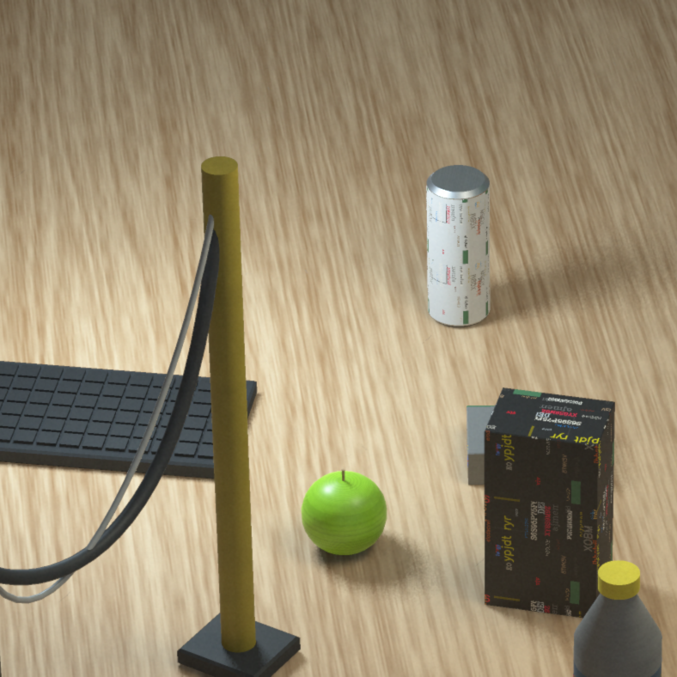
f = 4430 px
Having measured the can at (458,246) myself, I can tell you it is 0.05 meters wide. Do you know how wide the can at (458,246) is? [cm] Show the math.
Physical size = 5.0 cm (from the question)
Answer: 5.0 cm
